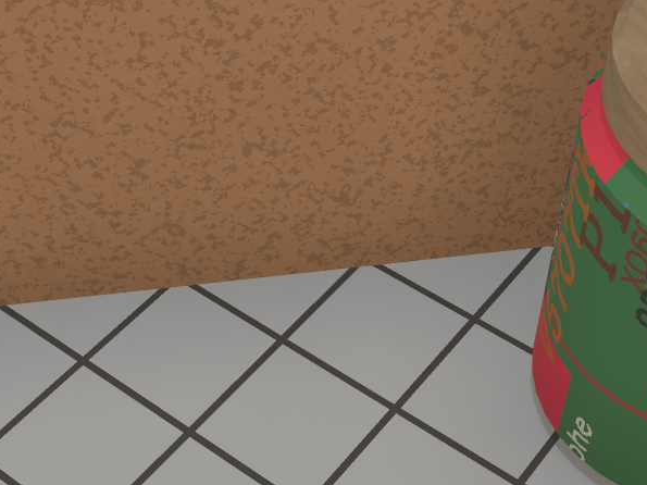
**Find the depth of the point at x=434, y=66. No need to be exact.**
27 cm

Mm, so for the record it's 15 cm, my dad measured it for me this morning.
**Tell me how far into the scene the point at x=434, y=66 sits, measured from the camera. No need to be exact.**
15 cm

